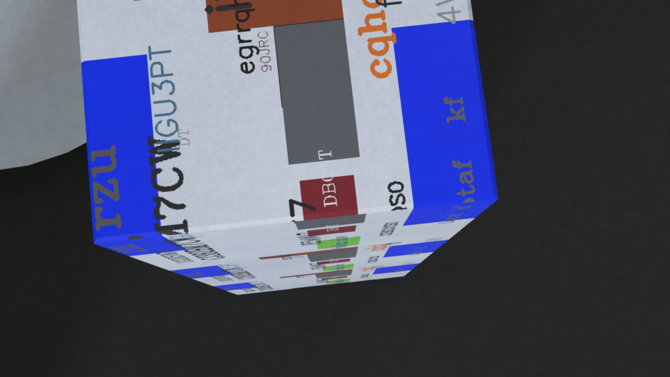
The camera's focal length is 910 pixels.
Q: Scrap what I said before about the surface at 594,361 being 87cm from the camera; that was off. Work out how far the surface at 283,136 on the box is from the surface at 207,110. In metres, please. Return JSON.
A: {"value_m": 0.013}
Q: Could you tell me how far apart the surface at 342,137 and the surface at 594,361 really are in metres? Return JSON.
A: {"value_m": 0.243}
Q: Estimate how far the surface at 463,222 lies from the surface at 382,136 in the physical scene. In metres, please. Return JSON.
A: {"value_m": 0.038}
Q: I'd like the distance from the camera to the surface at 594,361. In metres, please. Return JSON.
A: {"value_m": 0.358}
